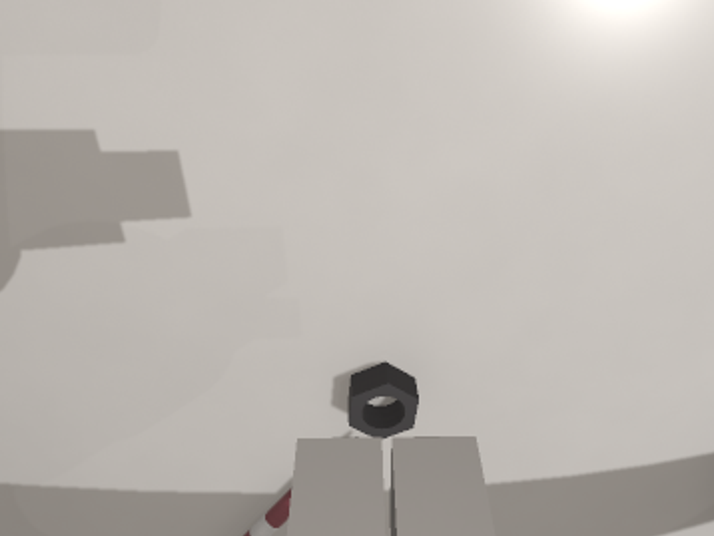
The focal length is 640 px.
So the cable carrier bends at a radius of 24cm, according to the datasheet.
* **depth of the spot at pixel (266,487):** 27.7cm
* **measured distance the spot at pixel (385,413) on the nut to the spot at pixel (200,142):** 12.3cm
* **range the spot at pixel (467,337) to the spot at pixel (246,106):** 11.4cm
